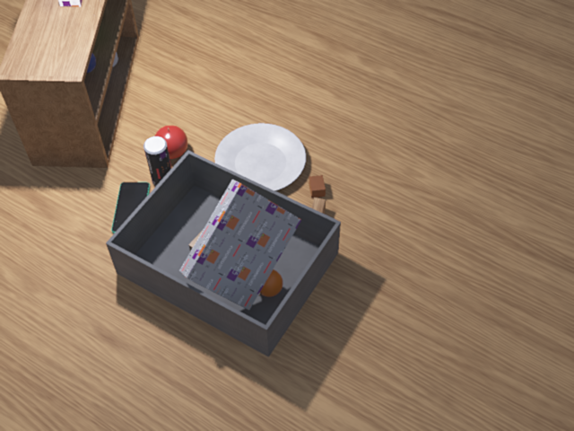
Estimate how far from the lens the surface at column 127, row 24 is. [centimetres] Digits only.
214
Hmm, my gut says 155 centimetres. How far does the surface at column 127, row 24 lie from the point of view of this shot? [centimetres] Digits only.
214
